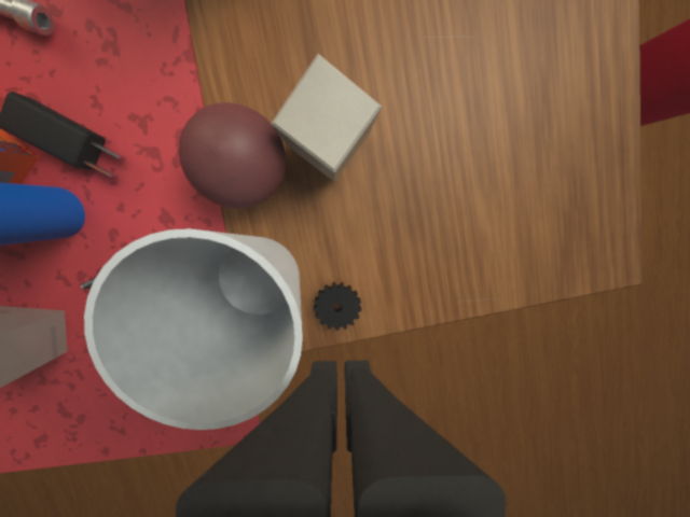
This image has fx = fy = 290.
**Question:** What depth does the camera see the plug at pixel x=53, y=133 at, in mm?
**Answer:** Depth: 172 millimetres.

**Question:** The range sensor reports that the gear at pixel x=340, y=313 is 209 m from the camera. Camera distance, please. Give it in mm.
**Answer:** I think there's been a mix-up: it looks like 209 millimetres, not 209 m.

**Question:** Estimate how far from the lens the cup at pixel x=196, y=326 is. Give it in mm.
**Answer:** Estimated at 169 millimetres.

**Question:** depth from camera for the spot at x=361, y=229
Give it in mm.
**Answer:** Estimated at 206 millimetres.

